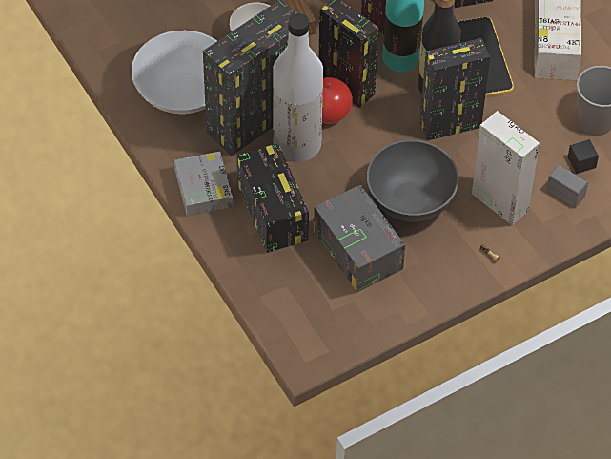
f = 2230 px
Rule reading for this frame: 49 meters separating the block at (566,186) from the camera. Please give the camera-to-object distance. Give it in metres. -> It looks closer to 3.42 meters, so I'd double-check that 49 meters.
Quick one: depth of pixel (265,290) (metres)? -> Roughly 3.36 meters
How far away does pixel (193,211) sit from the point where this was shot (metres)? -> Roughly 3.43 meters
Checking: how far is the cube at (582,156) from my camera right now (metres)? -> Roughly 3.46 meters
